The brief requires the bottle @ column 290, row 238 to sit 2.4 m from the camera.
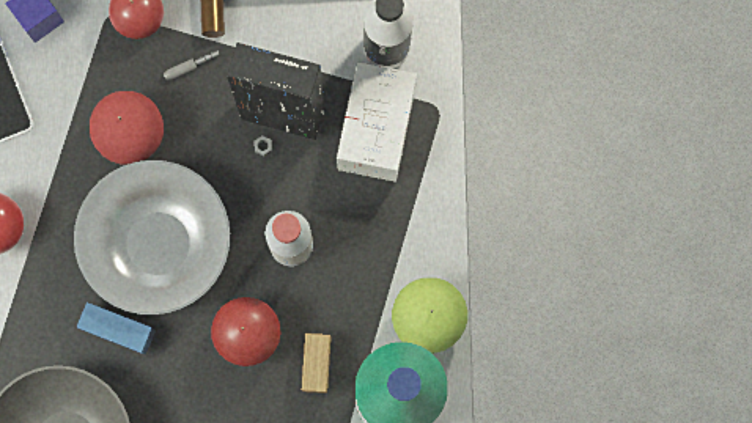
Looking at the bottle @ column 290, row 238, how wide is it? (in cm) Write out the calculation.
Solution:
Depth ≈ 144.8 cm
Opposite edges: (266, 238), (310, 238)
Apparent size = 310 − 266 = 44 px
Focal length ≈ 1370 px
True size = depth × apparent size ÷ focal length = 144.8 × 44 ÷ 1370 = 4.7 cm
